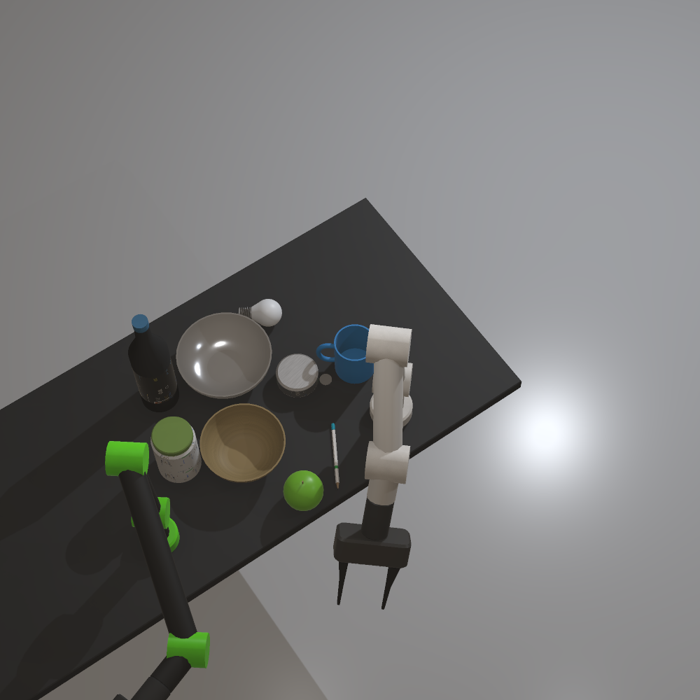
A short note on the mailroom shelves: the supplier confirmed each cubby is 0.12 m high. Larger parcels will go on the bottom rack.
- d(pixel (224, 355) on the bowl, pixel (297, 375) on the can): 0.17 m
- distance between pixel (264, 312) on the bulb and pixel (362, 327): 0.21 m
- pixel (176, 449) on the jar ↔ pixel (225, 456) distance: 0.16 m
